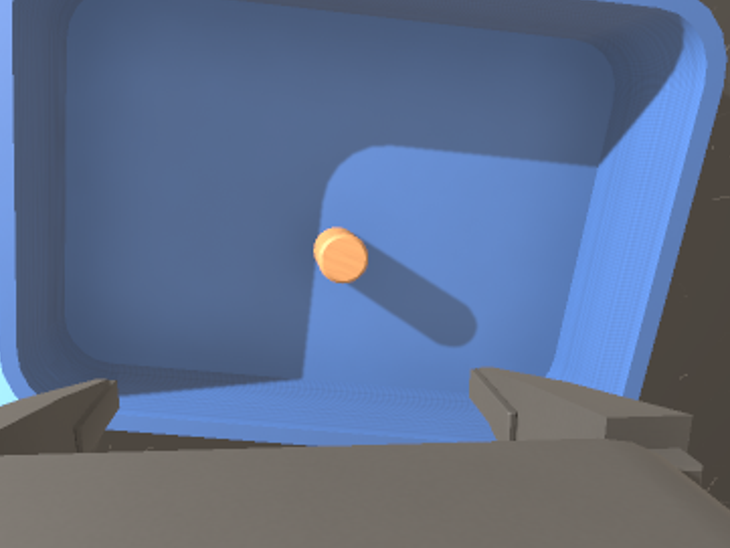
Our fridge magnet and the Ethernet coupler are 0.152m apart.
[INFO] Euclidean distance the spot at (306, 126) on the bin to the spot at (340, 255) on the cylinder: 0.062m
